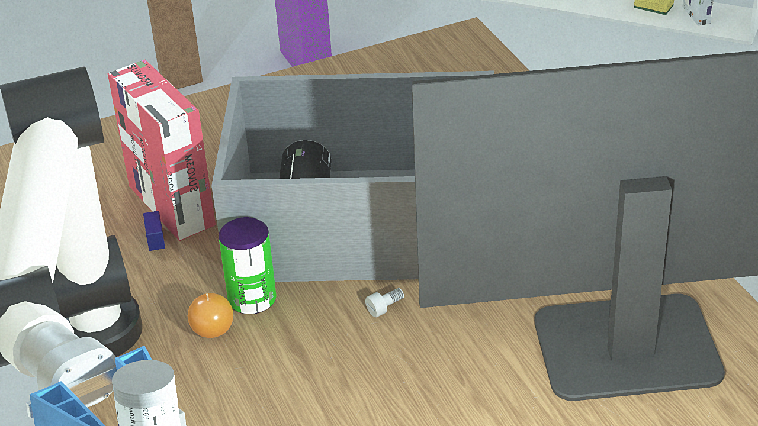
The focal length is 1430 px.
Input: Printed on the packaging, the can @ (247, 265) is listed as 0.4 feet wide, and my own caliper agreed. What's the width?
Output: 0.4 feet
